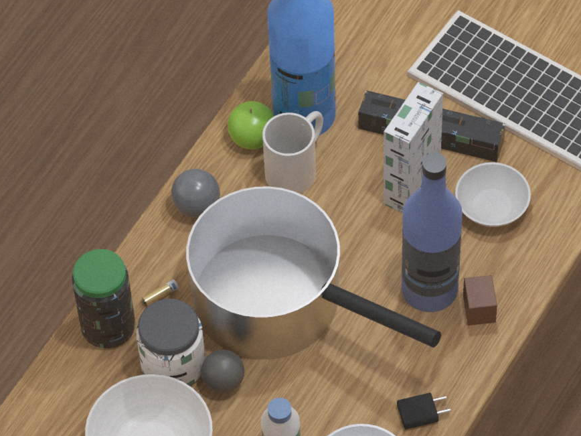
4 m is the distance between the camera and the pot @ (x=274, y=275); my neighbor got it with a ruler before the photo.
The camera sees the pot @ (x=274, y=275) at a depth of 4 m.
